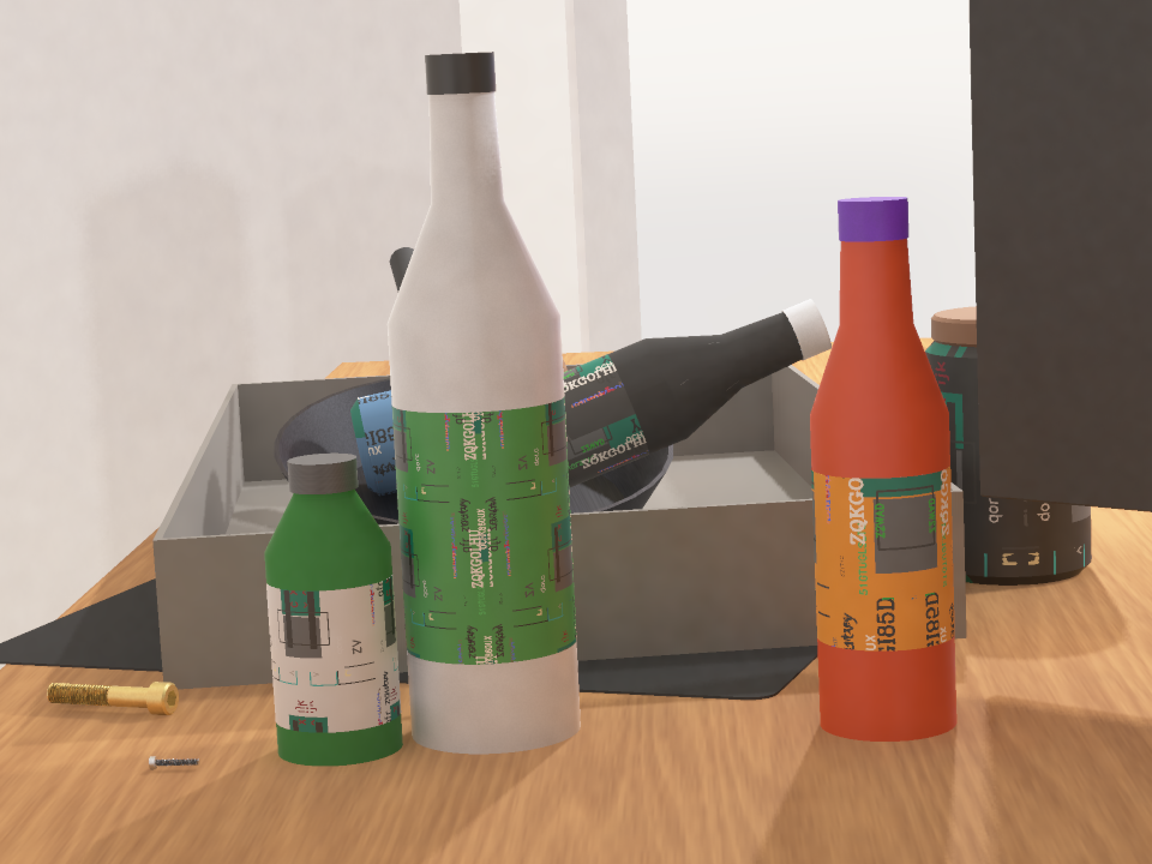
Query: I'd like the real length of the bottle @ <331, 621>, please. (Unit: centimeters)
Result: The span of the bottle @ <331, 621> along its longest direction is 13.5 cm.
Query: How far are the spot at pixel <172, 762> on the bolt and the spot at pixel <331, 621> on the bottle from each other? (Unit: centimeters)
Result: The direct distance between the spot at pixel <172, 762> on the bolt and the spot at pixel <331, 621> on the bottle works out to 9.6 cm.
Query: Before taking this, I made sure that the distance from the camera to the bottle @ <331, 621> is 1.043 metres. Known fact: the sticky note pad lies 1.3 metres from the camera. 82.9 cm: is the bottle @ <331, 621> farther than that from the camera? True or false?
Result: true
